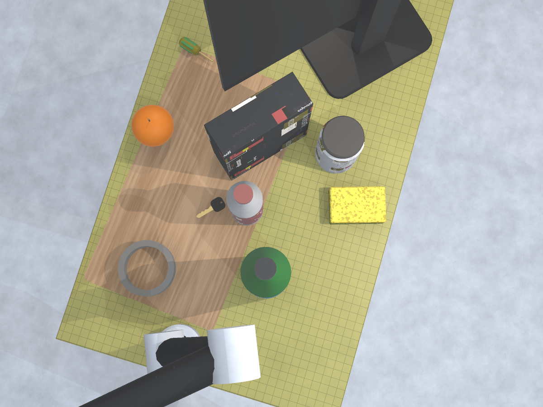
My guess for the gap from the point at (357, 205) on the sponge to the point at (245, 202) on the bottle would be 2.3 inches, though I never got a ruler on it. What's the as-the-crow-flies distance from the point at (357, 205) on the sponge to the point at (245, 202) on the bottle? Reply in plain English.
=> Around 9.6 inches.
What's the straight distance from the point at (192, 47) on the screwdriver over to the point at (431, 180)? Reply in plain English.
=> About 43.6 inches.
